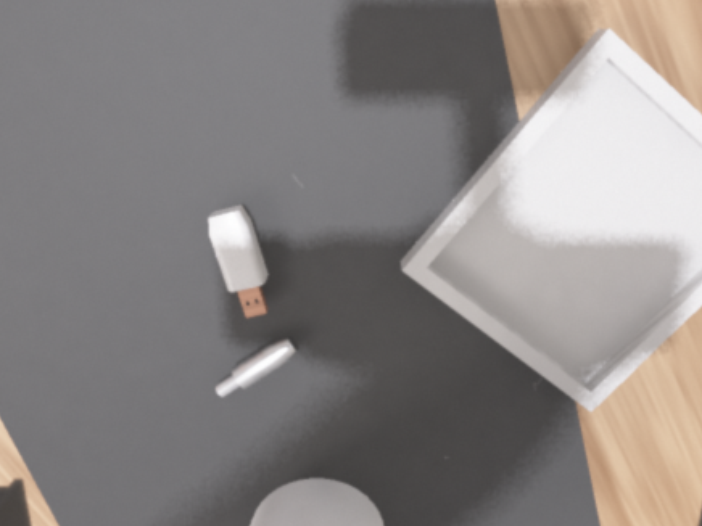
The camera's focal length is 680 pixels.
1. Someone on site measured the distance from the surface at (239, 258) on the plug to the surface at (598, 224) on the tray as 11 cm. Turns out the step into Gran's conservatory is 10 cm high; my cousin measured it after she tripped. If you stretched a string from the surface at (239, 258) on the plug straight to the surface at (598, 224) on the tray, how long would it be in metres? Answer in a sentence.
Between the surface at (239, 258) on the plug and the surface at (598, 224) on the tray, the distance is 0.11 m.
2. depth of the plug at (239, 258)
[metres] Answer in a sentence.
The plug at (239, 258) has a depth from the camera of 0.205 m.
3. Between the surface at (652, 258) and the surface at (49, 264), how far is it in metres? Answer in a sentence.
In the real scene, the surface at (49, 264) and the surface at (652, 258) are separated by 0.19 m, point to point.
